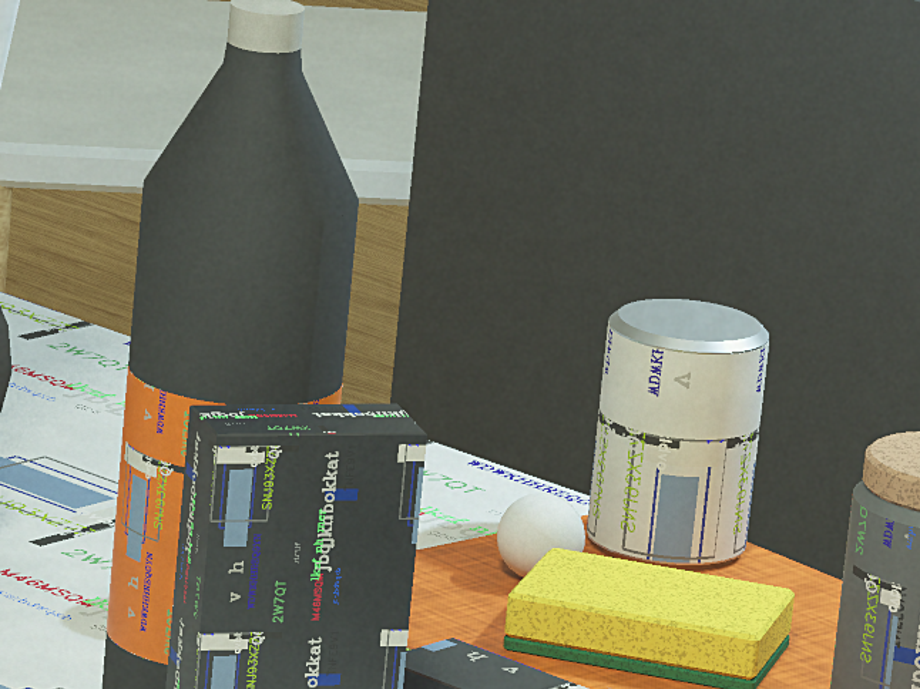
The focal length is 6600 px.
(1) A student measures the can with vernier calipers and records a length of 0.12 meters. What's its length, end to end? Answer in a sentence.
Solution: It's 0.12 meters long.
